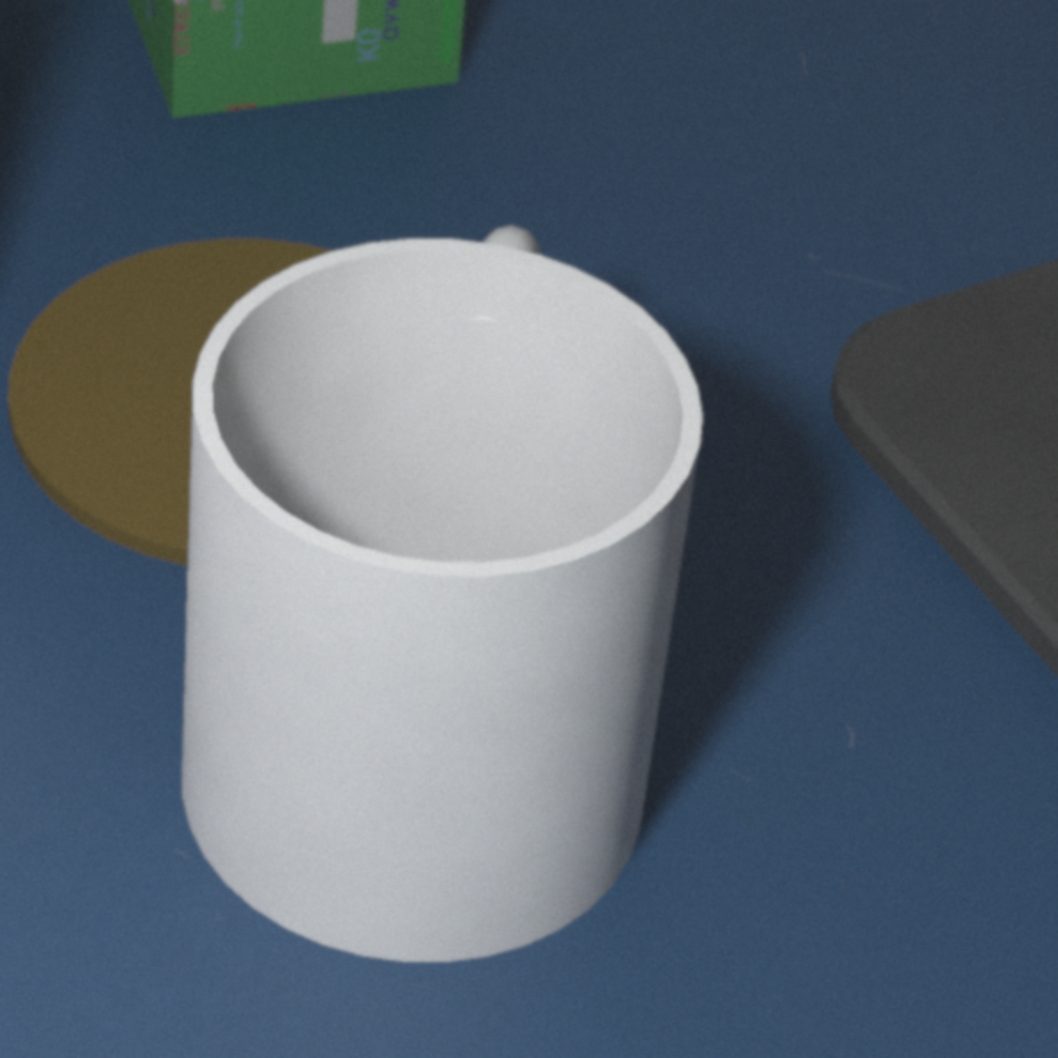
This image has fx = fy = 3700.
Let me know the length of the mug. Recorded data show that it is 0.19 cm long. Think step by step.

0.19 cm can't be right, so I'll go by the picture.
Distance ≈ 62.6 cm
Opposite edges: (431, 959), (452, 239)
Size in the image = sqrt((452 - 431)^2 + (959 - 239)^2) = 720 px
Real size = distance * size in the image / focal length = 62.6 * 720 / 3700 = 12.2 cm
